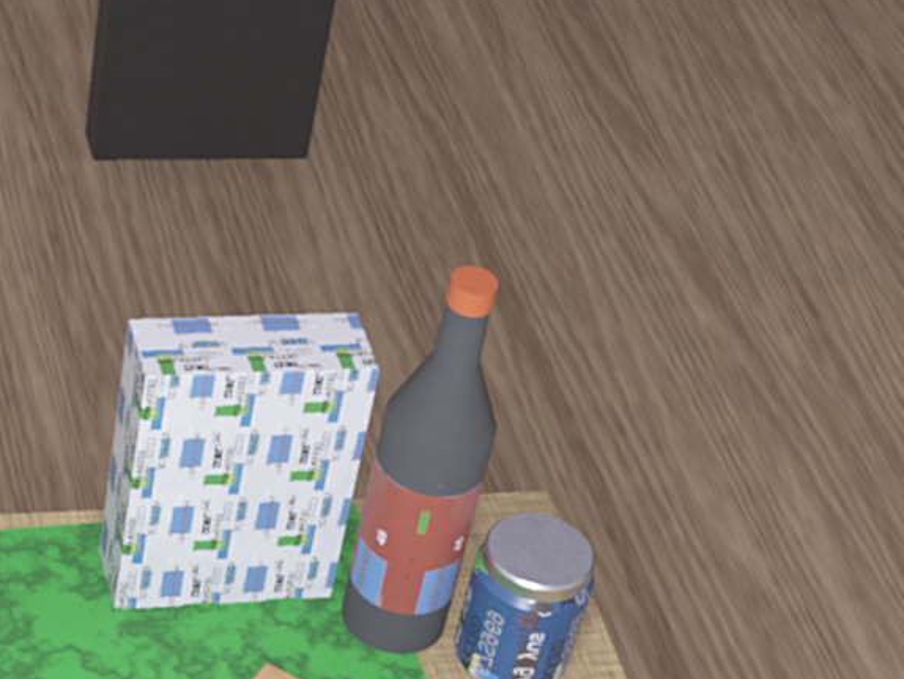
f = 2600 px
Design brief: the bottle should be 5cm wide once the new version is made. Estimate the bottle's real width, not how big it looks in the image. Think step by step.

Depth ≈ 174.3 cm
Opposite edges: (377, 446), (484, 472)
Size in the image = sqrt((484 - 377)^2 + (472 - 446)^2) = 110 px
Real size = depth * size in the image / focal length = 174.3 * 110 / 2600 = 7.4 cm
